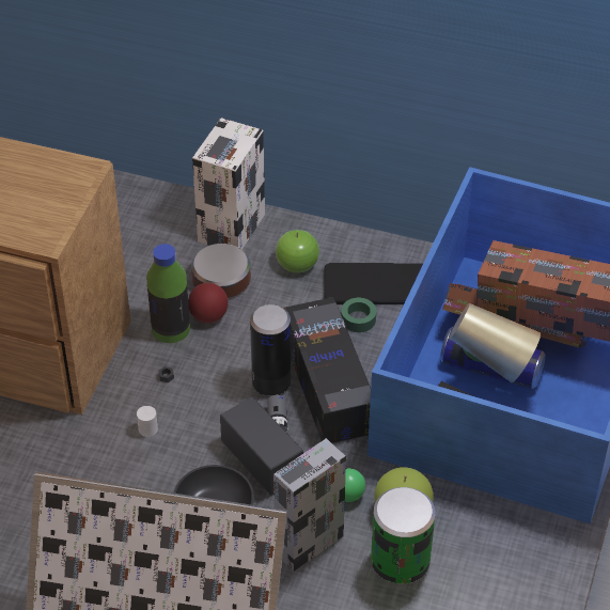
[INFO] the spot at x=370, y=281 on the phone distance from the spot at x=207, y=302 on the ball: 25 cm.
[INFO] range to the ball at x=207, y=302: 230 cm.
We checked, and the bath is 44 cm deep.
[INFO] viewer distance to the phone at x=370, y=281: 239 cm.
